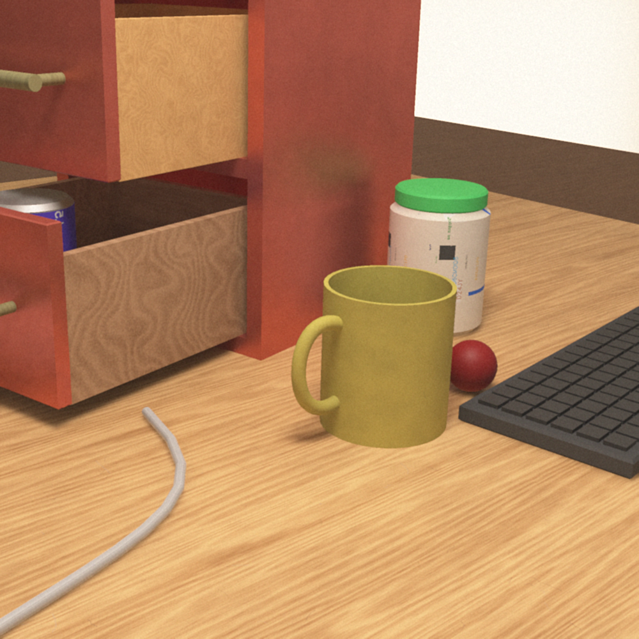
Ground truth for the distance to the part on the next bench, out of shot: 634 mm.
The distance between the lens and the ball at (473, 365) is 742 mm.
